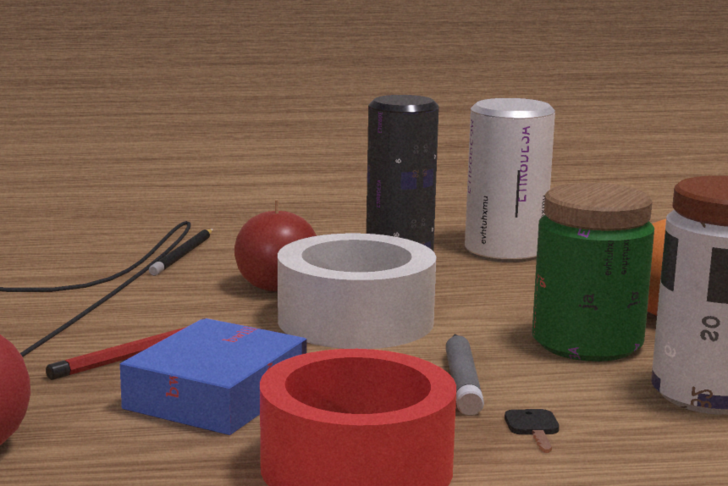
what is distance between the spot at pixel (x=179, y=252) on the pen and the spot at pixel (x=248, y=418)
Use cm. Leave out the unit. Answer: 32
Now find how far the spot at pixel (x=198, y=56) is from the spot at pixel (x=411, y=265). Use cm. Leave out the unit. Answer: 129.9
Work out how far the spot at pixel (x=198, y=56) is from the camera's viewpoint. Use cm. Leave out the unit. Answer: 209.3
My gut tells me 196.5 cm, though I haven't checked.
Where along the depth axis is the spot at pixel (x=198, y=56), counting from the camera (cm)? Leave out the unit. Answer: 209.3
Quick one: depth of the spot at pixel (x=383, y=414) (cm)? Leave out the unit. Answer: 63.4
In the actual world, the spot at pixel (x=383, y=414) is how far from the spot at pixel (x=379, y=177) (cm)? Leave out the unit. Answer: 36.8
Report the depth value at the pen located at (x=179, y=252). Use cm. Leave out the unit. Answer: 102.9
